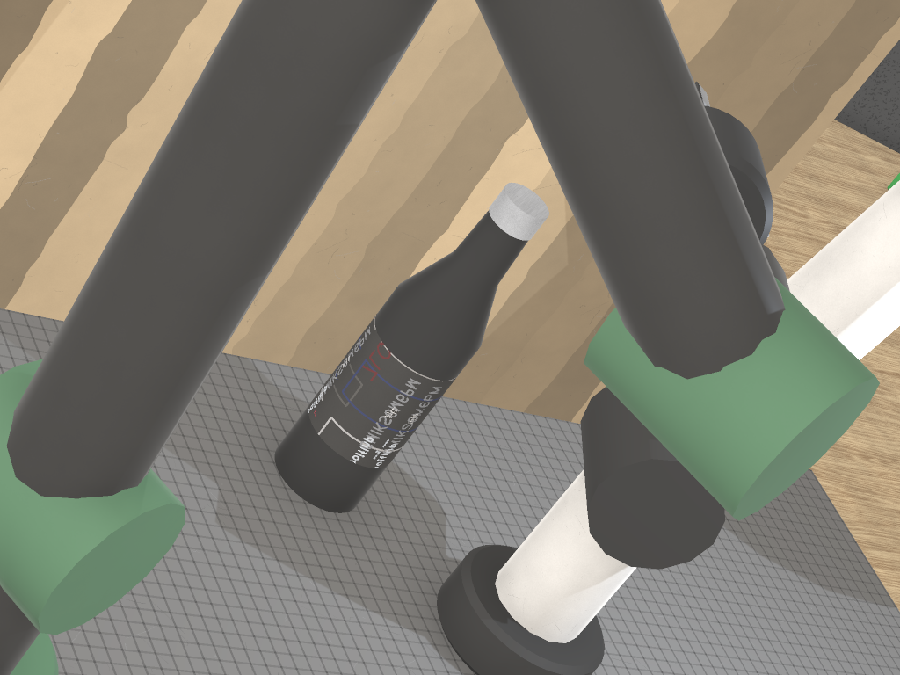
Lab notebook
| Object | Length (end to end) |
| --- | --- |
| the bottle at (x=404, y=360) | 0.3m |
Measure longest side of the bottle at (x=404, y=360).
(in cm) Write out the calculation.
Real size ≈ 30.0 cm (given)
So the length is 30.0 cm.
